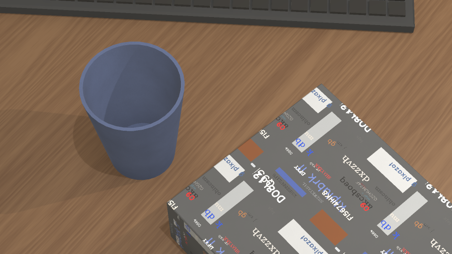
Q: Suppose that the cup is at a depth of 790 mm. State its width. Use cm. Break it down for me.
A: Distance from the camera = 79.0 cm (given)
Edge pixels: (96, 130), (184, 85)
Apparent span = √((184 − 96)² + (130 − 85)²) = 99 px
Focal length ≈ 970 px
Real span = distance from the camera × apparent span ÷ focal length = 79.0 × 99 ÷ 970 = 8.1 cm
